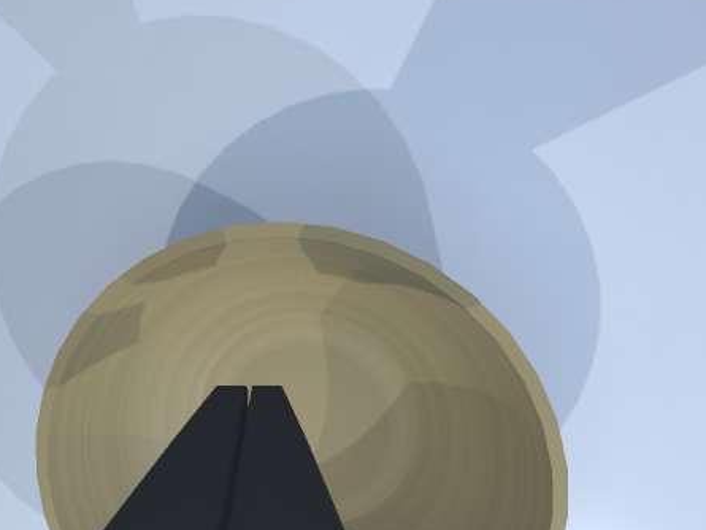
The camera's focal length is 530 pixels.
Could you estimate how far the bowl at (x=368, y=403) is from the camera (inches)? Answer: Roughly 5.9 inches.
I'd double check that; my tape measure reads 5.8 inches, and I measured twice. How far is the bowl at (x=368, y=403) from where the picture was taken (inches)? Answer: 5.8 inches.
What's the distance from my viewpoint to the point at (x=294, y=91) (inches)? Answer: Roughly 5.6 inches.
